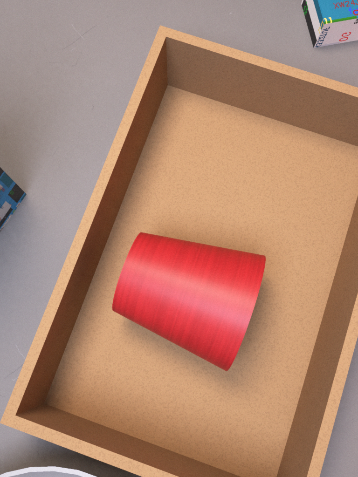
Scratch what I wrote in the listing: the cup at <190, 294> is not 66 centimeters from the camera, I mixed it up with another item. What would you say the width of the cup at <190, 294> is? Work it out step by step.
Distance from the camera ≈ 33.4 cm
Endpoints: (121, 272), (251, 315)
Span in the image = √((251 - 121)² + (315 - 272)²) = 137 px
Focal length ≈ 510 px
Actual span = distance from the camera · span in the image / focal length = 33.4 · 137 / 510 = 9.0 cm
